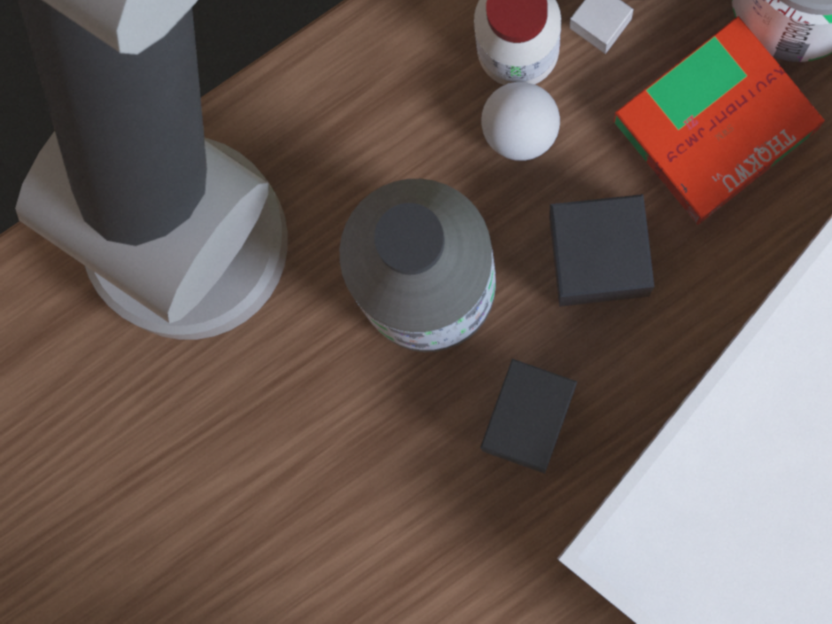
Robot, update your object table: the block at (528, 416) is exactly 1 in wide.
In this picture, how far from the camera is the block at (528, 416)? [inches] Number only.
31.5
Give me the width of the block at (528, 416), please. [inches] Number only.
1
